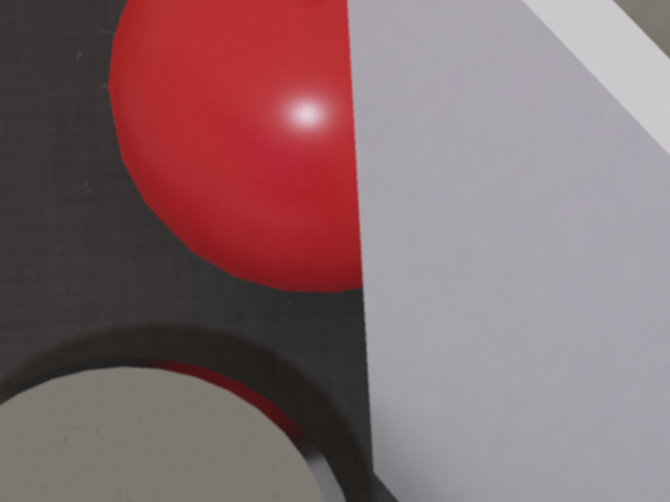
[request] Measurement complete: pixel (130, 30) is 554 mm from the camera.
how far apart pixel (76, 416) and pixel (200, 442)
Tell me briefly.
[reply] 21 mm
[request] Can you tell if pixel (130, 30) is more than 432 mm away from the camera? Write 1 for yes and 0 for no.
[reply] 1
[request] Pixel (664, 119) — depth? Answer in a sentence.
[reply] It's 376 mm away.
